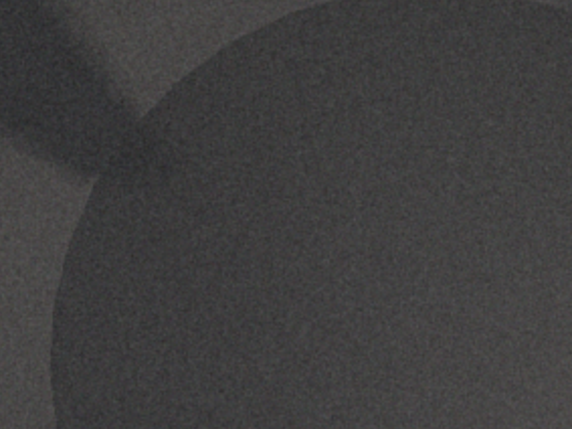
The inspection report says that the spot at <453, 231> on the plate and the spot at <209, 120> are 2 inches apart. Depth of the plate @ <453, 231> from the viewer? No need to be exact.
About 7 inches
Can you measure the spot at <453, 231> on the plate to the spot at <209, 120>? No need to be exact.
2 inches
